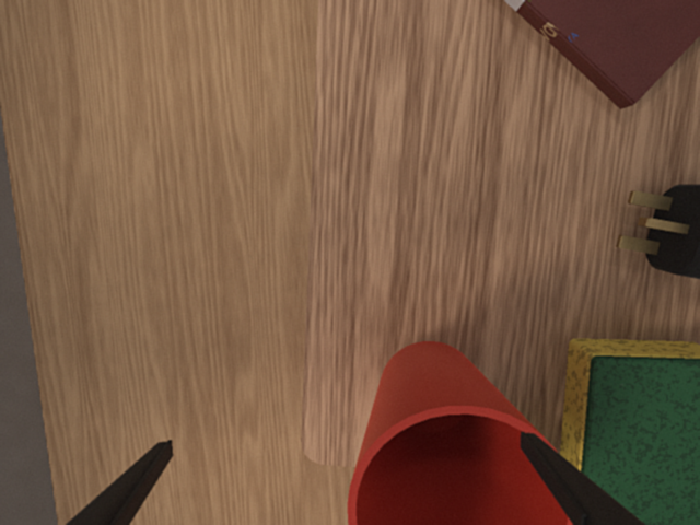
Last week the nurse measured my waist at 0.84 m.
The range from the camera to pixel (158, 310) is 0.28 m.
